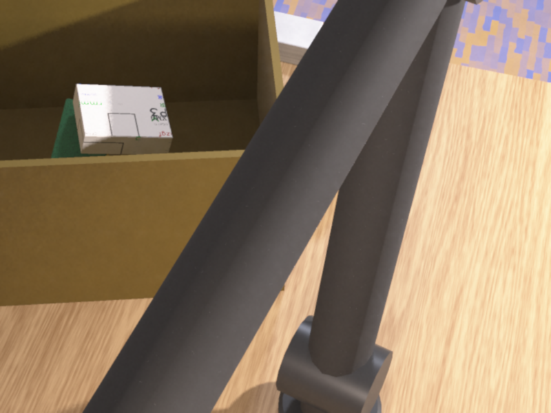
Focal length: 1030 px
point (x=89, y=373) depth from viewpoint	104.7 cm
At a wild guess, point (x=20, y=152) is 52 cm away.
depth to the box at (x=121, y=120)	106.4 cm
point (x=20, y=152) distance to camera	123 cm
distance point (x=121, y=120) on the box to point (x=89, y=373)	26.1 cm
